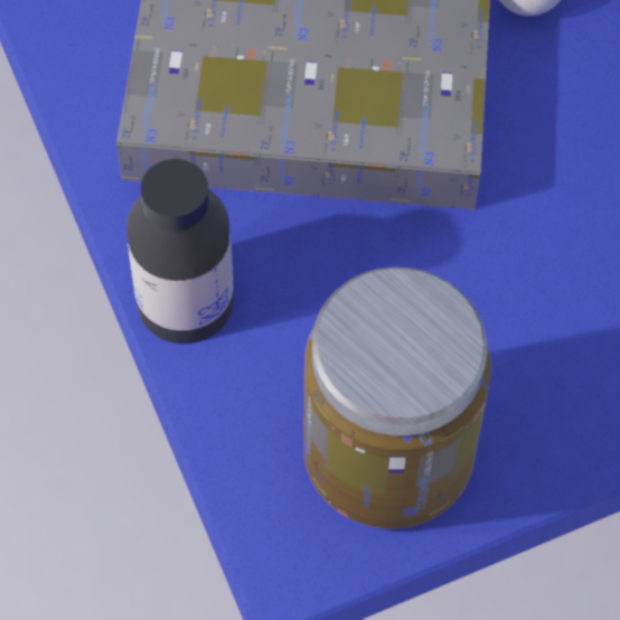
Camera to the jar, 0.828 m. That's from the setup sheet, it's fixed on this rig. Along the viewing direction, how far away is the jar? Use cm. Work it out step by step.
Depth = 82.8 cm (as stated)
So the depth is 82.8 cm.
